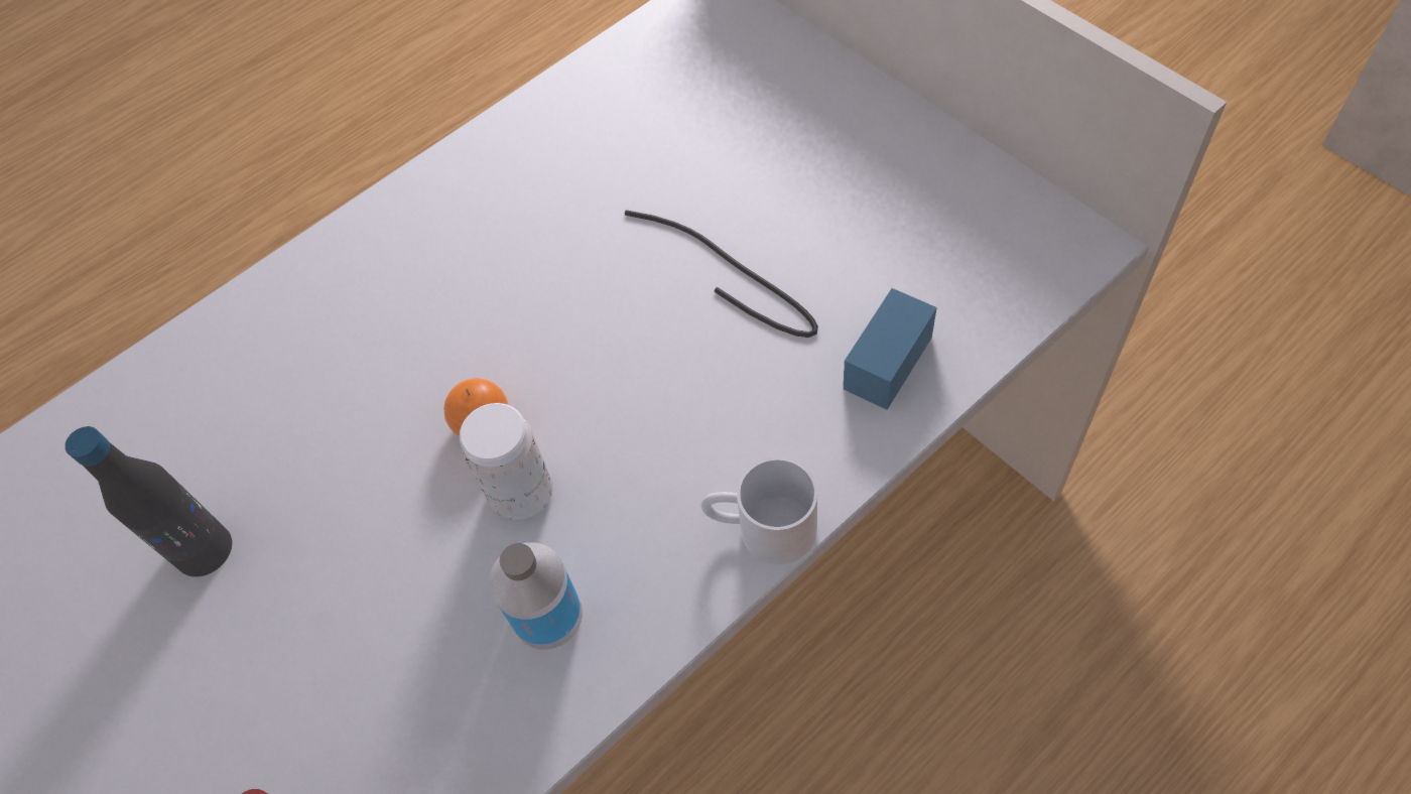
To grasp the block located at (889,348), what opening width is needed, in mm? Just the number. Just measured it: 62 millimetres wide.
62
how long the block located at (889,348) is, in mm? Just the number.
120
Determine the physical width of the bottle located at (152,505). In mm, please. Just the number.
58
